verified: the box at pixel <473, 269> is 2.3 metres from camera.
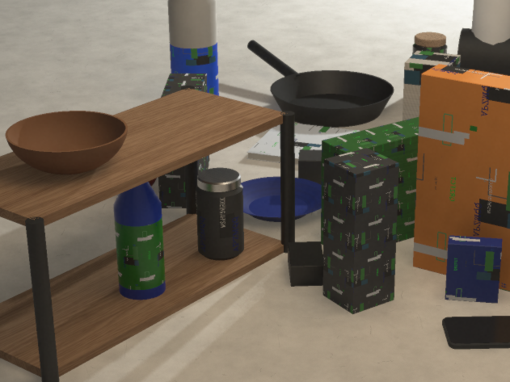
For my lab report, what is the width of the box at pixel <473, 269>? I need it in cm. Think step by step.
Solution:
Distance from the camera = 230.0 cm (your figure)
Edges: (447, 267), (499, 271)
Size in the image = sqrt((499 - 447)^2 + (271 - 267)^2) = 52 px
Focal length: about 1230 px
Real size = distance from the camera * size in the image / focal length = 230.0 * 52 / 1230 = 9.7 cm
